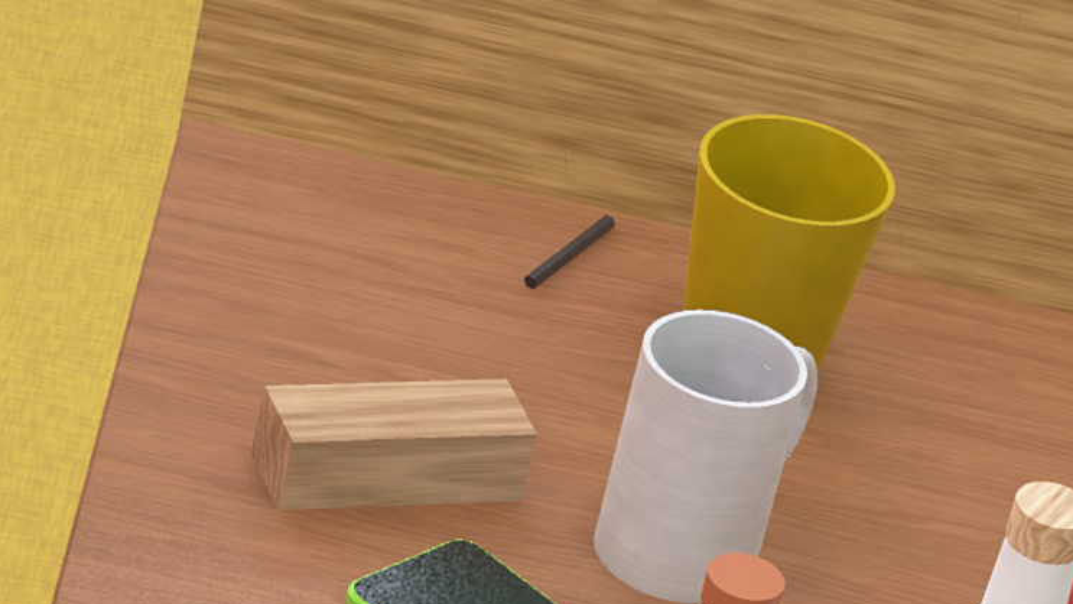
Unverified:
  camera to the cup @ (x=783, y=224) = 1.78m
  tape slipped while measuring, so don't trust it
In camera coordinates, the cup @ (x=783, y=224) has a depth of 2.79m.
